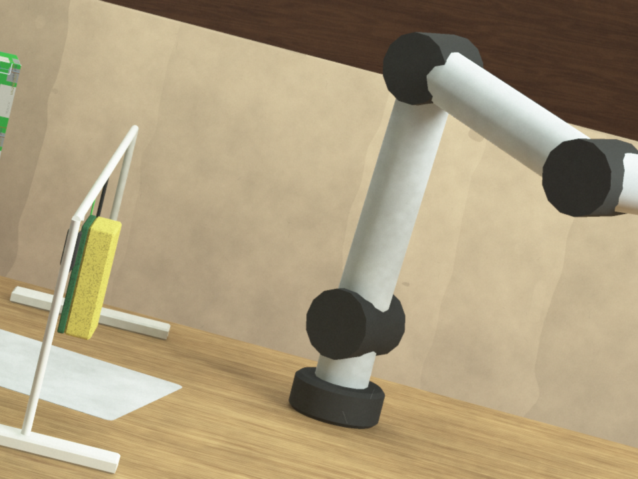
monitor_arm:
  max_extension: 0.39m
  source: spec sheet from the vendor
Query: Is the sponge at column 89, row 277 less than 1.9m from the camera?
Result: no
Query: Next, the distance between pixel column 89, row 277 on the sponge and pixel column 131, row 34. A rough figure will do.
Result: roughly 0.8m
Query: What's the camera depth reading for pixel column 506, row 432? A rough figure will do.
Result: roughly 3.2m
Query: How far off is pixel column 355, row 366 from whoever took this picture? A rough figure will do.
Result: roughly 3.1m
